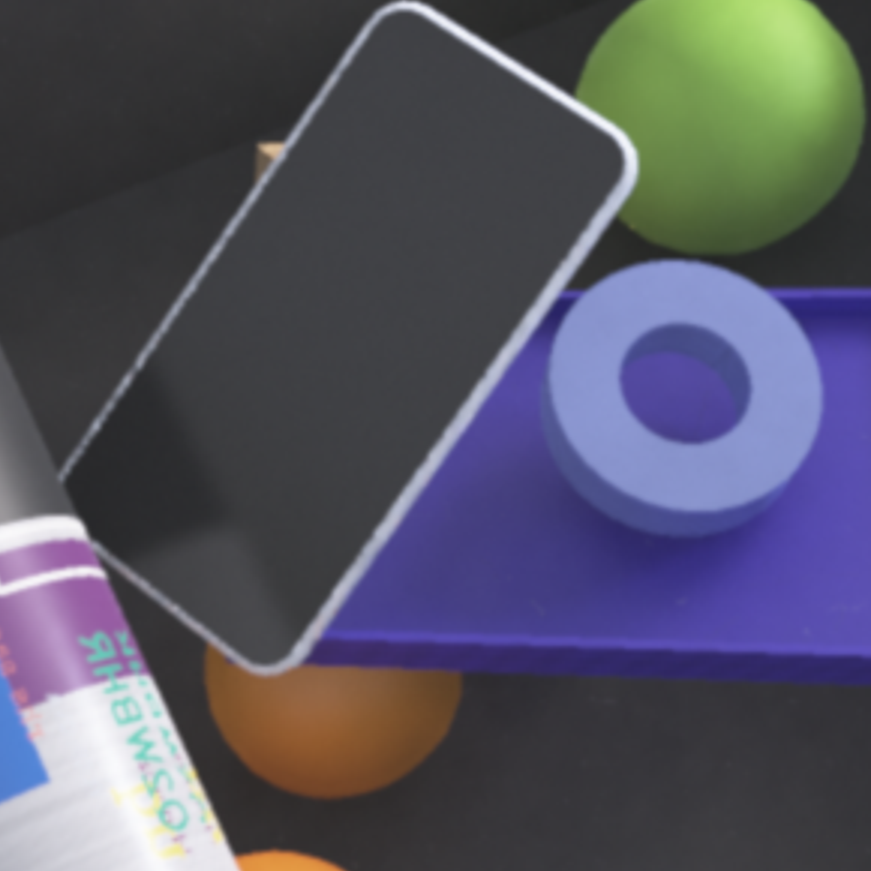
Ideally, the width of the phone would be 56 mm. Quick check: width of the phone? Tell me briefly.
That'd be about 75 mm.

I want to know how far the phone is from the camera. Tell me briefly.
It's 568 mm away.

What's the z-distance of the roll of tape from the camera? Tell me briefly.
The roll of tape sits about 587 mm away.

